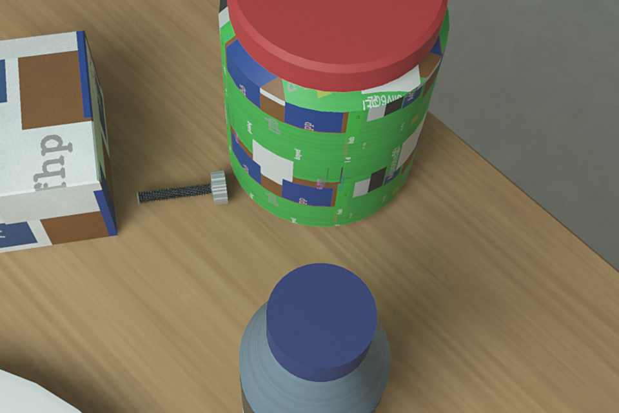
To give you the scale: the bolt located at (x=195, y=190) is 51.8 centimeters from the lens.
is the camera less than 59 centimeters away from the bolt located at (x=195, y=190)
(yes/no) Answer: yes
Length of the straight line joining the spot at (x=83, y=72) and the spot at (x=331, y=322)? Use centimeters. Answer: I get 23.1 centimeters.
